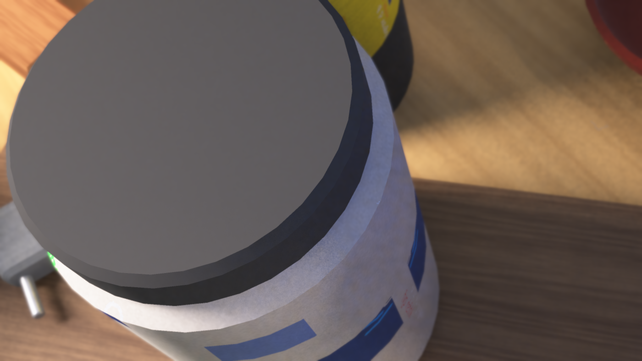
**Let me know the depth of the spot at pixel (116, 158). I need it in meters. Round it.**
0.17 m

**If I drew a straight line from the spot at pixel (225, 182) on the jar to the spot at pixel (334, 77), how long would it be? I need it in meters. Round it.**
0.03 m

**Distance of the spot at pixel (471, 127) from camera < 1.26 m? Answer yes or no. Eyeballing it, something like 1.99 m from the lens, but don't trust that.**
yes

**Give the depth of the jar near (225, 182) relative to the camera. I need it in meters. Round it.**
0.16 m

